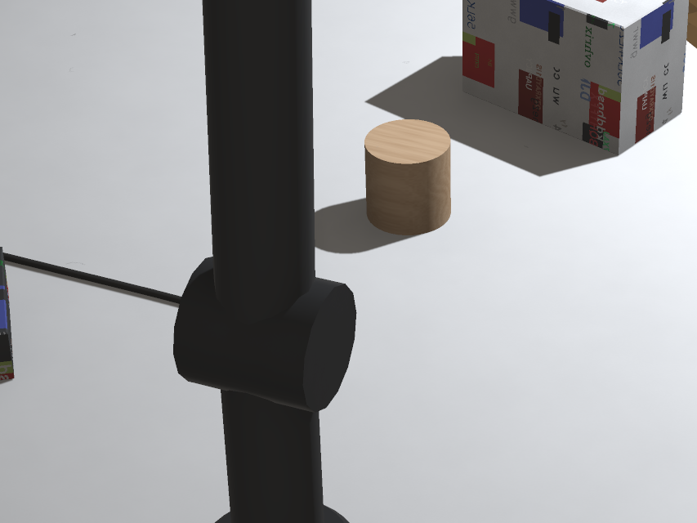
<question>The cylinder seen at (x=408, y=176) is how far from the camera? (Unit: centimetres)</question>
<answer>119.3</answer>
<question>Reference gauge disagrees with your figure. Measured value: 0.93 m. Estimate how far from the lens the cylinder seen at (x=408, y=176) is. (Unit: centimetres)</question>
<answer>93</answer>
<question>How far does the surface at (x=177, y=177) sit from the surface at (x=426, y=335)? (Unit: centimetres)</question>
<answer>16.5</answer>
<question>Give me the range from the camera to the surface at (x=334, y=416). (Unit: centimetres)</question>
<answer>84.5</answer>
